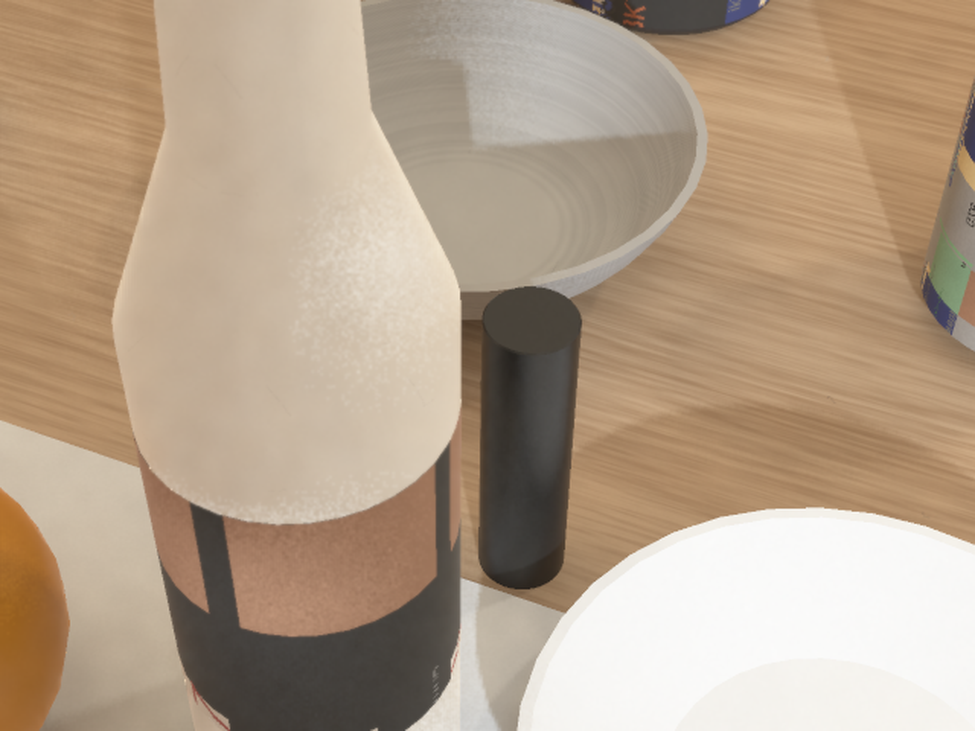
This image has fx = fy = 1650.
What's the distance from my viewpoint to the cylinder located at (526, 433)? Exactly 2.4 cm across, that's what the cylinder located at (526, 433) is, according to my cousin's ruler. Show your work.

True span: about 2.4 cm (from the question)
Edge pixels: (480, 437), (571, 438)
Span in the image = sqrt((571 - 480)^2 + (438 - 437)^2) = 91 px
Distance from the camera = focal length * true span / span in the image = 1650 * 2.4 / 91 = 43.5 cm
